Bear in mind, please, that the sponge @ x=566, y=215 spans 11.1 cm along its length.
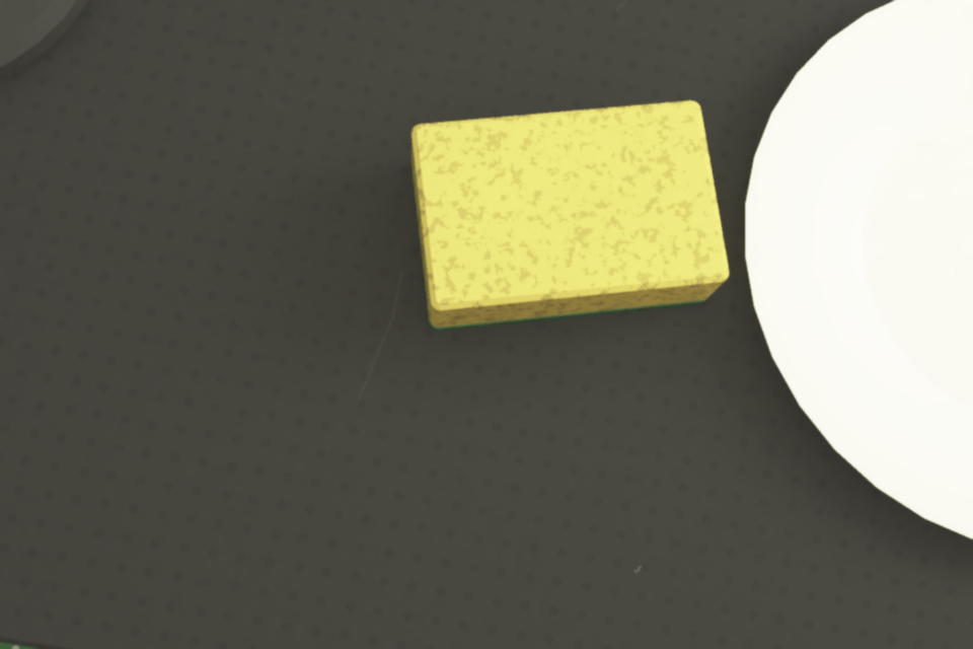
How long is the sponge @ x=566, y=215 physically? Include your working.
Physical size ~ 11.1 cm, as given
Answer: 11.1 cm
